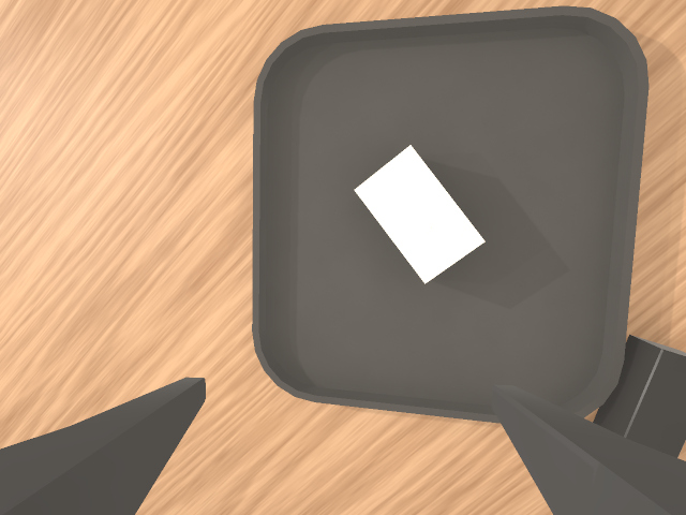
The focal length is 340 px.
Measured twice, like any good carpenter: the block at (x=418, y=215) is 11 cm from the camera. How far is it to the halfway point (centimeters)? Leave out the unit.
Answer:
5.5
